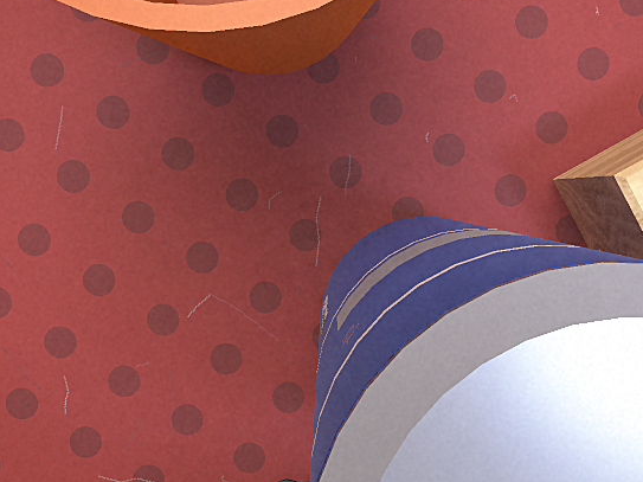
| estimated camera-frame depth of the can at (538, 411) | 0.058 m |
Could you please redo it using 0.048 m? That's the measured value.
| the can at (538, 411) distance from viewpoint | 0.048 m |
